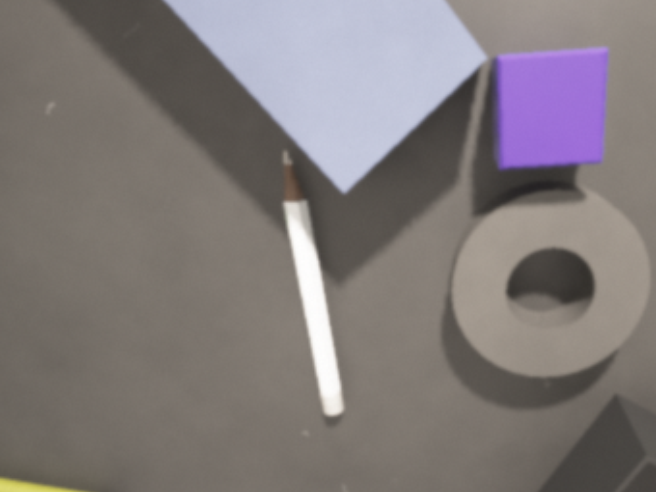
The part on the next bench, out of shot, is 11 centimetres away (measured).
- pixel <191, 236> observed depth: 22.9 centimetres.
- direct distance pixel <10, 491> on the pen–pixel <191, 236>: 15.8 centimetres.
